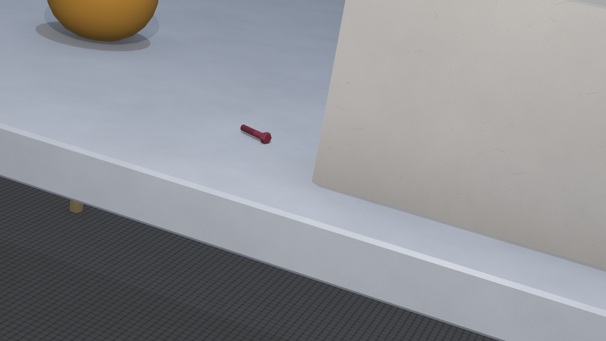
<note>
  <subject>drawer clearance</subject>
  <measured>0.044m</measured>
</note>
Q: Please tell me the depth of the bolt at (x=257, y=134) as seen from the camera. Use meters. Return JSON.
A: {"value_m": 0.552}
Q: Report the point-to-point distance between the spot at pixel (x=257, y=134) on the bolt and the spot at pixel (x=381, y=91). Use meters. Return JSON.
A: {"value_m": 0.102}
